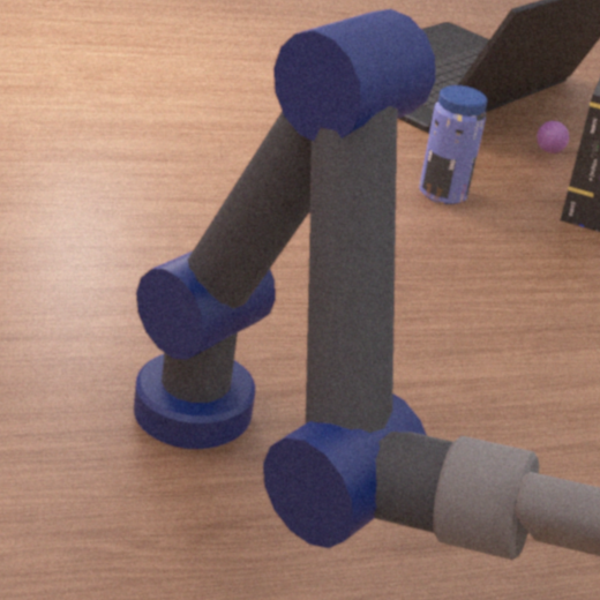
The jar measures 0.2 ft across.
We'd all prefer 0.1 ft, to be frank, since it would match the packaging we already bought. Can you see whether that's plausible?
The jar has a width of 0.2 ft.
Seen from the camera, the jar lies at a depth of 4.8 ft.
